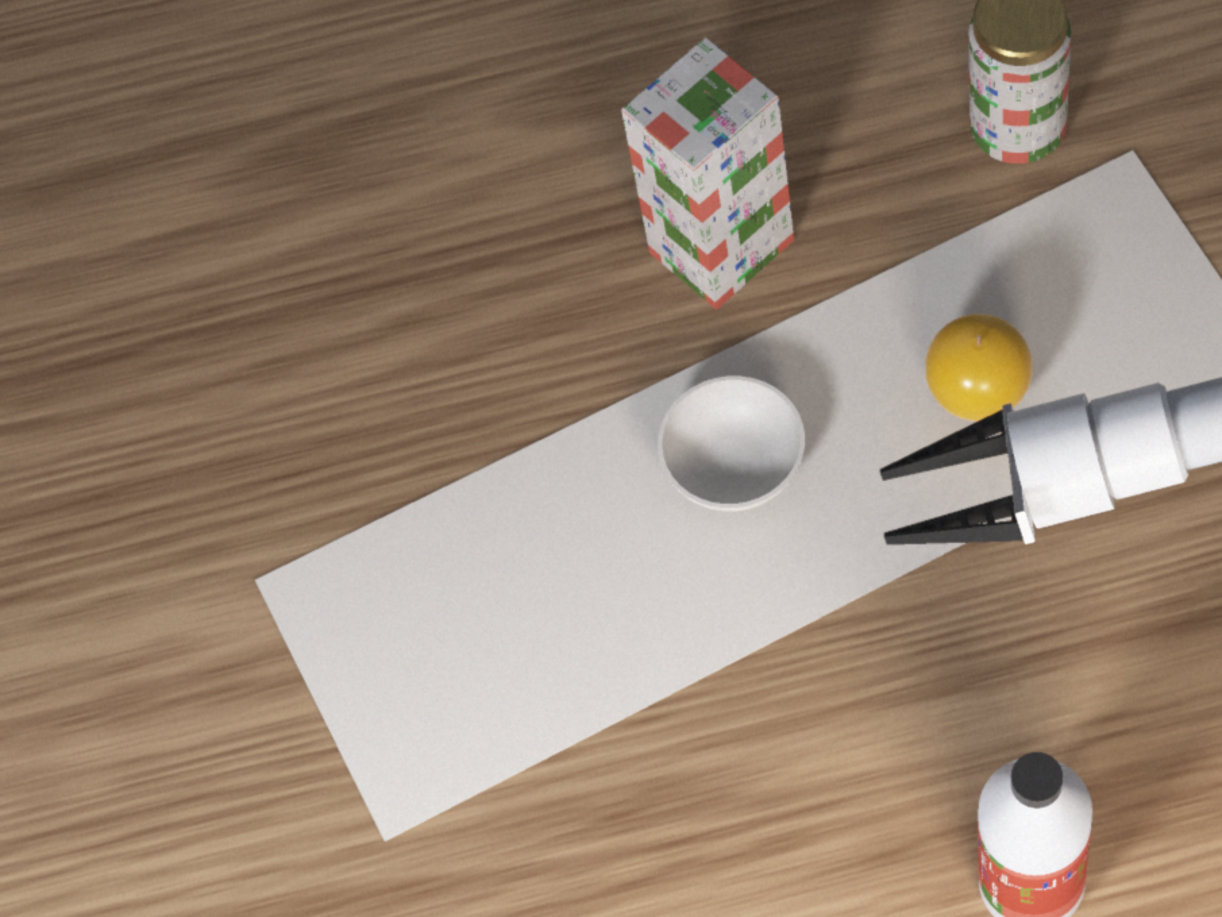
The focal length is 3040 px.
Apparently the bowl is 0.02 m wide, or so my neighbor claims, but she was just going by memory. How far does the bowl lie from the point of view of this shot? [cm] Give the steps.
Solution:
Physical size ≈ 9.8 cm
Edges: (658, 443), (804, 443)
Size in pixels = 804 - 658 = 146 px
Distance from the camera = focal length * physical size / size in pixels = 3040 * 9.8 / 146 = 204.1 cm
